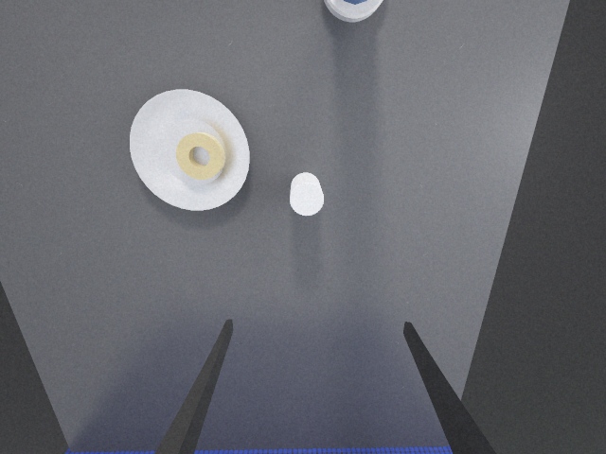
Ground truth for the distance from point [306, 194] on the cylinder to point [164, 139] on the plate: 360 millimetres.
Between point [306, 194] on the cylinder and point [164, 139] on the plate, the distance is 360 millimetres.
